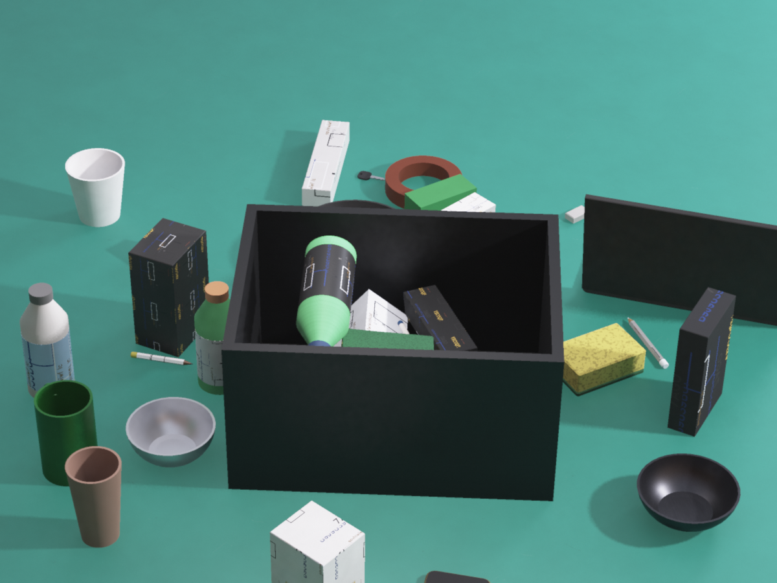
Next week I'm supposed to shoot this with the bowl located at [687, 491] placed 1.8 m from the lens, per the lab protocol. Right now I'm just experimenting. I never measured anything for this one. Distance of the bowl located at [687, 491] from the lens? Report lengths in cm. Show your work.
Physical size ≈ 12.2 cm
Edges: (638, 492), (740, 492)
Size in the image = 740 - 638 = 102 px
Focal length ≈ 2020 px
Distance = focal length × physical size / size in the image = 2020 × 12.2 / 102 = 241.6 cm
